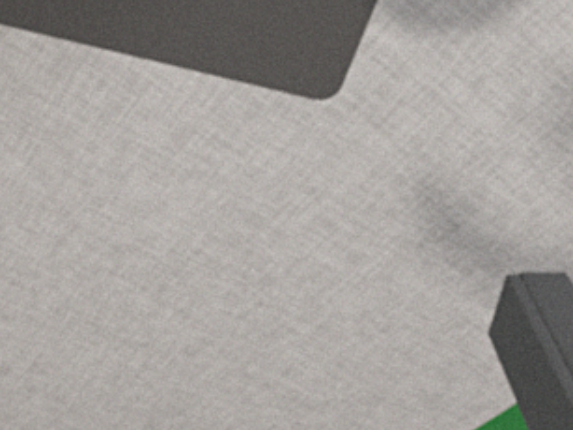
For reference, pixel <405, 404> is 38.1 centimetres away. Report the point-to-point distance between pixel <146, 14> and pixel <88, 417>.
23.9 centimetres
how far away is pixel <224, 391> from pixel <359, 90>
18.7 centimetres
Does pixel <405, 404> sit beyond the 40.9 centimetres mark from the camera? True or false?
False
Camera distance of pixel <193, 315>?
32.7 centimetres
